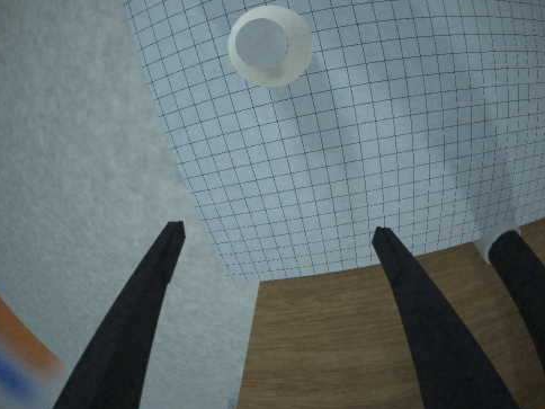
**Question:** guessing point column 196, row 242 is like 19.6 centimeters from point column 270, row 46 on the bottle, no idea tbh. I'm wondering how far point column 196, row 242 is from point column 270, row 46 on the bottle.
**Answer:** About 120 centimeters.

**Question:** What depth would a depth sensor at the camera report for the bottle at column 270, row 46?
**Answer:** About 13.6 centimeters.

